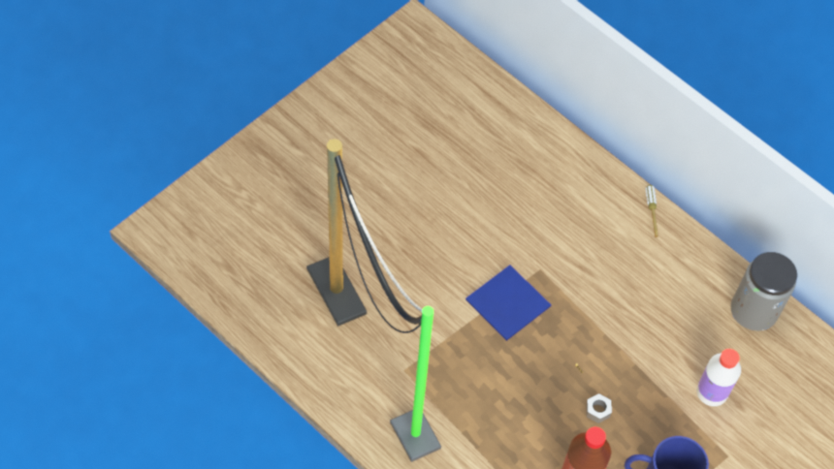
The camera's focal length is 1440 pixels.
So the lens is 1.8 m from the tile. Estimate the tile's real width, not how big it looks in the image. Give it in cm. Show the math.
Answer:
Distance from the camera = 180.0 cm, as given
Edge pixels: (487, 281), (529, 322)
Size in pixels = sqrt((529 - 487)**2 + (322 - 281)**2) = 59 px
Physical size = distance from the camera * size in pixels / focal length = 180.0 * 59 / 1440 = 7.4 cm
